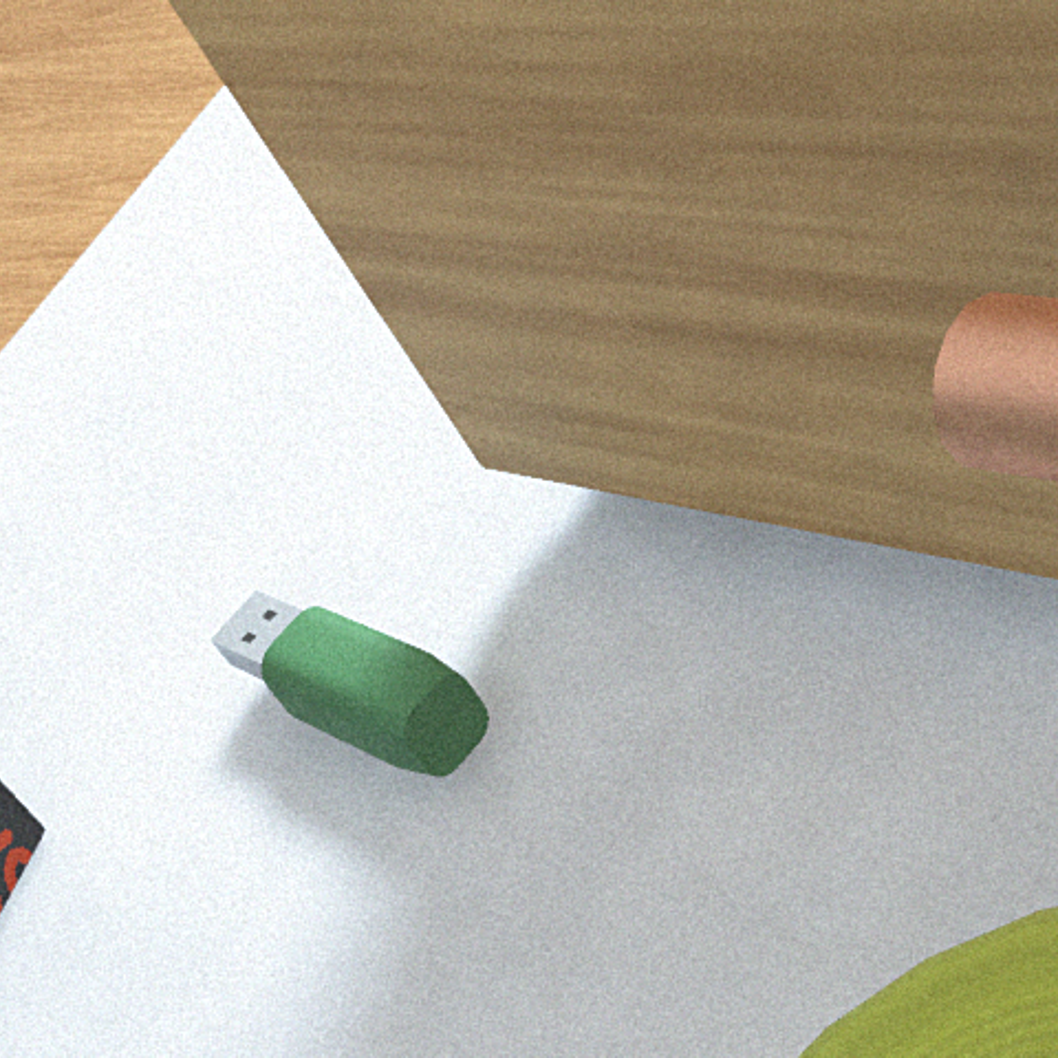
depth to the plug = 26.2 centimetres
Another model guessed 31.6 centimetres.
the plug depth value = 26.2 centimetres
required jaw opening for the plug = 1.2 centimetres
